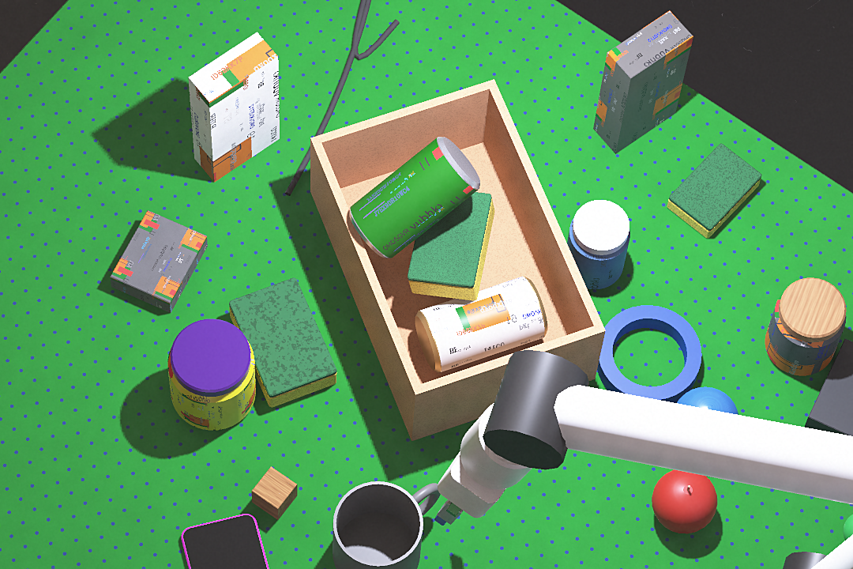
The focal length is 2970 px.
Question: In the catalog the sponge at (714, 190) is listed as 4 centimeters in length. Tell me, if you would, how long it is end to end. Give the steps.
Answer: Real span = 4.0 cm (as stated)
No estimate is needed, so the answer is 4.0 cm.
